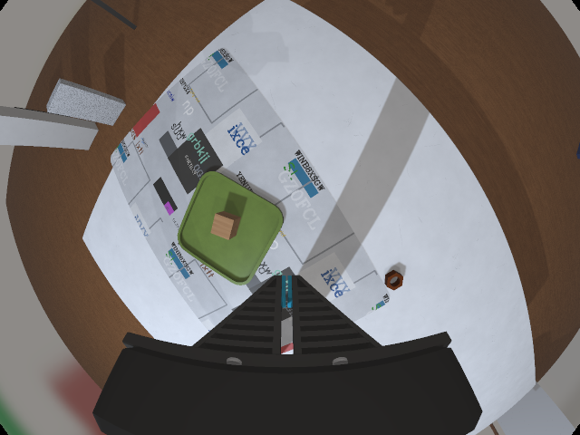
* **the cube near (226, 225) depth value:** 37 centimetres
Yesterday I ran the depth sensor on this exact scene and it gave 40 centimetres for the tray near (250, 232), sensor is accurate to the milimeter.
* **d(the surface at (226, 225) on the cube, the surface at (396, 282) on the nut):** 33 centimetres
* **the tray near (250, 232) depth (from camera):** 40 centimetres
